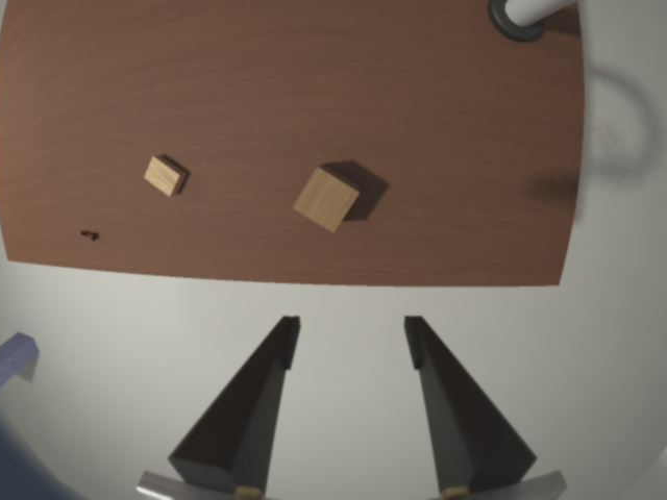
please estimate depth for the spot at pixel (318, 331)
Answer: 48 inches.
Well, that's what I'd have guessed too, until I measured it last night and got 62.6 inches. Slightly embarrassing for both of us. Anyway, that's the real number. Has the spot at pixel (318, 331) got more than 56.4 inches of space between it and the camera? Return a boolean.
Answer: True
